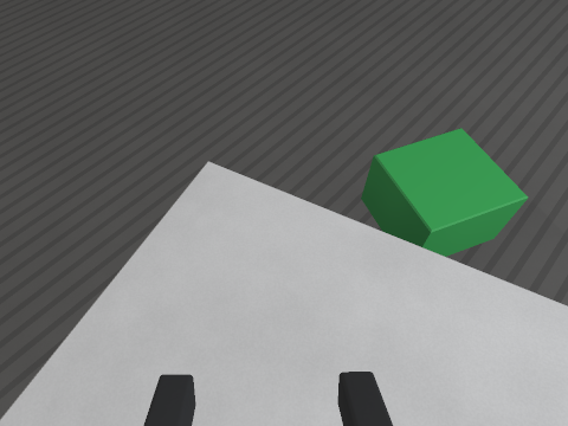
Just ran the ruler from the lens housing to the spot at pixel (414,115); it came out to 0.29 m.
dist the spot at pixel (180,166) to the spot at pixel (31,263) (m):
0.102
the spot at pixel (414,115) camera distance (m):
0.29
